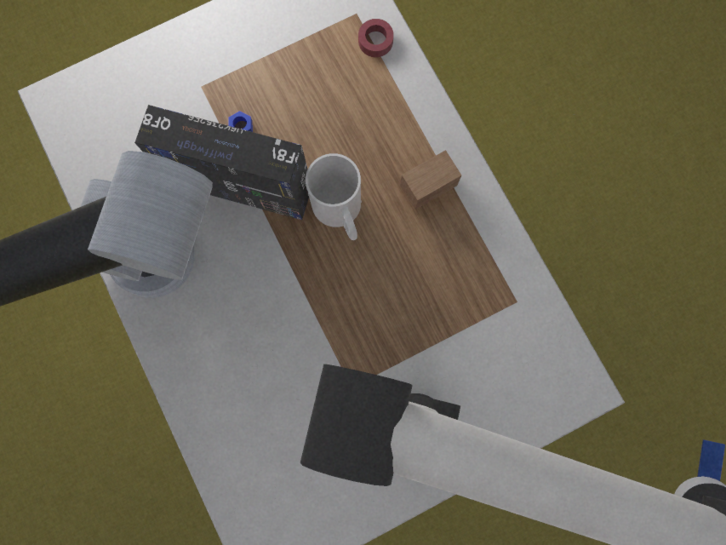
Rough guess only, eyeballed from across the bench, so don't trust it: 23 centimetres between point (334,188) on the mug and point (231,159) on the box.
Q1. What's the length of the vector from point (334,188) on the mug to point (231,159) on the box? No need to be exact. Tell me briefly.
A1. About 20 centimetres apart.

